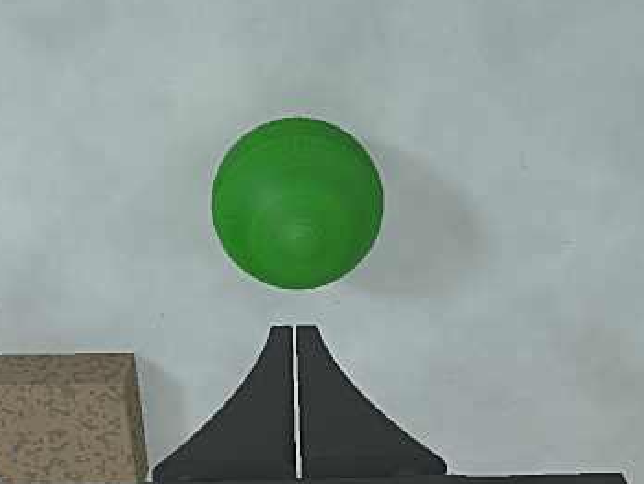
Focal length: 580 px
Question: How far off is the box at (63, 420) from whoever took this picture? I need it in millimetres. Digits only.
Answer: 275

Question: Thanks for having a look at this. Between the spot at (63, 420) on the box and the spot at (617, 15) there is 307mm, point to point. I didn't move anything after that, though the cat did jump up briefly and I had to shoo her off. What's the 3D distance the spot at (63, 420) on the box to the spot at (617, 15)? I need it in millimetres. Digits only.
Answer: 307

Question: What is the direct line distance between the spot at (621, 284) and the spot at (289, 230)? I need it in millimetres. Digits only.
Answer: 189

